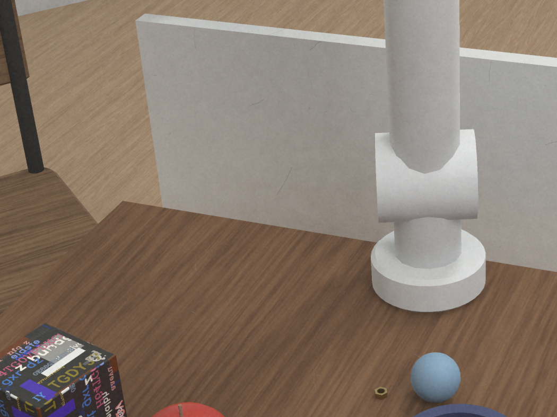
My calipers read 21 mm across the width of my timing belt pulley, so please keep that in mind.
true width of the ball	39 mm
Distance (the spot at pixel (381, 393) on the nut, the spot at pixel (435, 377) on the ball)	54 mm
